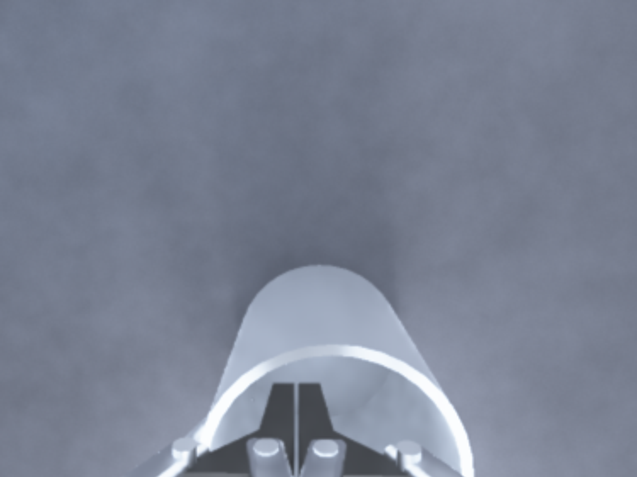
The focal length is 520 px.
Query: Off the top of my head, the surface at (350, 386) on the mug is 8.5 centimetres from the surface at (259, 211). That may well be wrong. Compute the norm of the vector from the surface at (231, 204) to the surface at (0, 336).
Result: 13.3 centimetres
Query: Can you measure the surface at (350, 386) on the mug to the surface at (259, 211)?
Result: 9.5 centimetres
